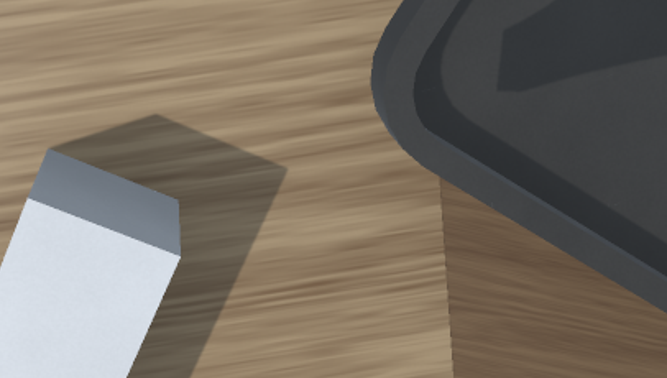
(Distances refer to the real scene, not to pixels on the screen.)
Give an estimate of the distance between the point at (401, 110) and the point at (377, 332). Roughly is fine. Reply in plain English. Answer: It's about 0.07m.
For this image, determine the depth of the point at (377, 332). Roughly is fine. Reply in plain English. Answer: The camera is 0.27m from the point at (377, 332).
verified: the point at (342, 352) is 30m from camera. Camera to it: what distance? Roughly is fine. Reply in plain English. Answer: 30m can't be right. It looks like about 0.27m.
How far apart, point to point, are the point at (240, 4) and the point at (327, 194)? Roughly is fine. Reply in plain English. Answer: That's roughly 0.05m.
